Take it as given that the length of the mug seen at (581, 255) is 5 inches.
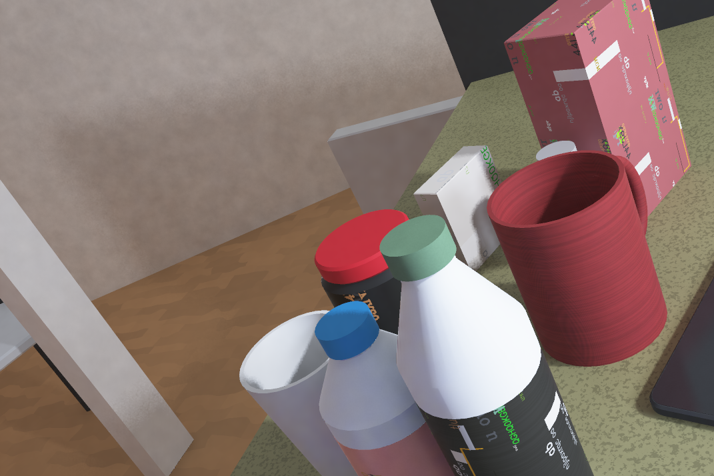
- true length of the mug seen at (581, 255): 5 inches
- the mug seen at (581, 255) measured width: 3 inches
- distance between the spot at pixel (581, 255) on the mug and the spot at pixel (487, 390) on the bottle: 5 inches
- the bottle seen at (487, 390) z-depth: 11 inches
